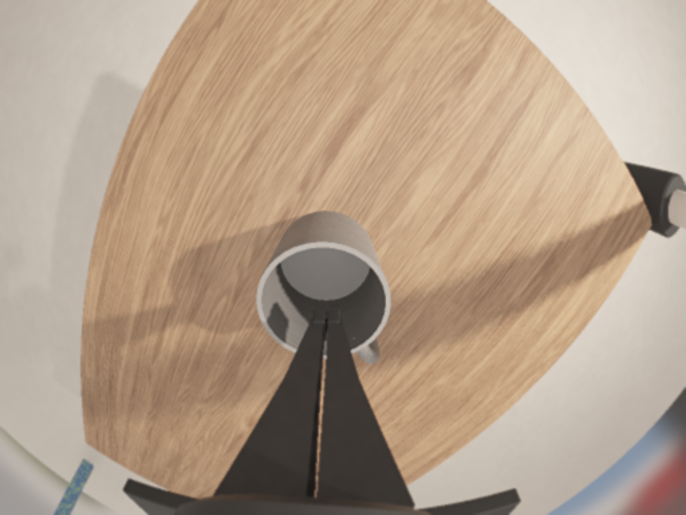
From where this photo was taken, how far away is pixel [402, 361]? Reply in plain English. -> It's roughly 297 mm from the lens.
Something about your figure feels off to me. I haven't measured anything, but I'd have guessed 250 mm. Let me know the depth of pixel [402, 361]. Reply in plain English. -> I'd estimate 297 mm.
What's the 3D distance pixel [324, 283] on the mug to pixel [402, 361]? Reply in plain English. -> 122 mm or so.
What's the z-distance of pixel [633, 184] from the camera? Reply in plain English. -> Pixel [633, 184] sits about 232 mm away.
